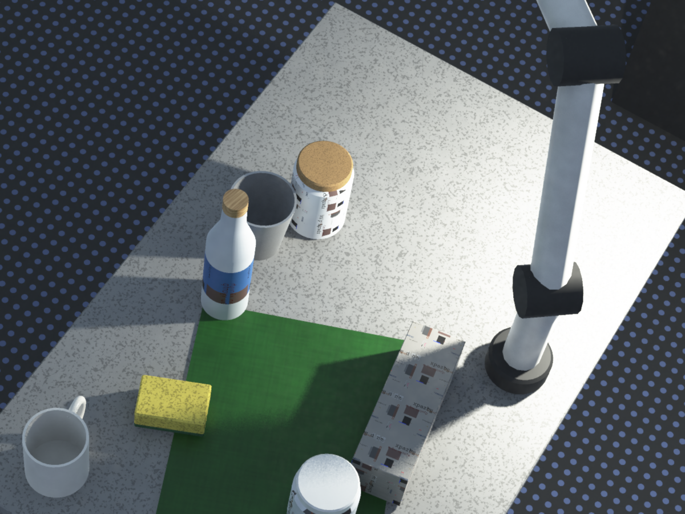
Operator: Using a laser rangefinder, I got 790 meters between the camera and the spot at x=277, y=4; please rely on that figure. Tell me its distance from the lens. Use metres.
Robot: 790 meters can't be right. It looks like about 3.54 meters.
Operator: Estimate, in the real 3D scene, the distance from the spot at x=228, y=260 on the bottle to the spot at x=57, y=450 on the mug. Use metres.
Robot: About 0.31 meters
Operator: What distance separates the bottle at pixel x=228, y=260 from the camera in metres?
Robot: About 2.18 meters
